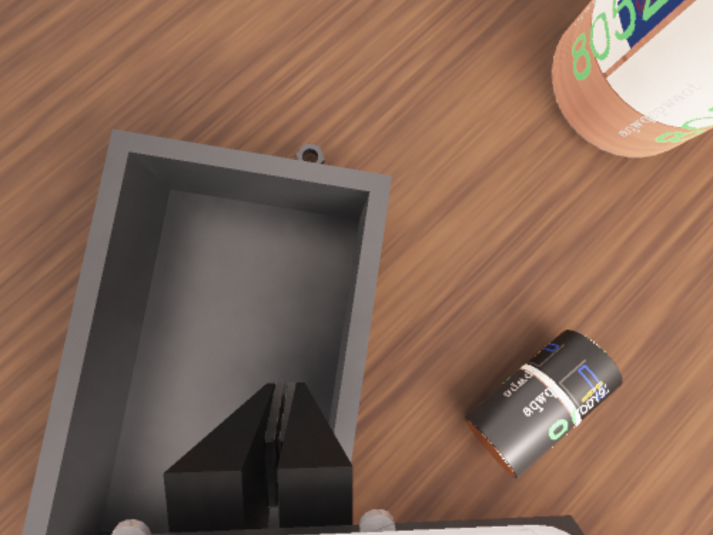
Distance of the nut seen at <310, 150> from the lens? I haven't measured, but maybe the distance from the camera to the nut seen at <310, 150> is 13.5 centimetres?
18.6 centimetres.
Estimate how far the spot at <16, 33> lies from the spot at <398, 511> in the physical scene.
23.4 centimetres.
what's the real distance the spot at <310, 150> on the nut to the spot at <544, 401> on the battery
12.4 centimetres.
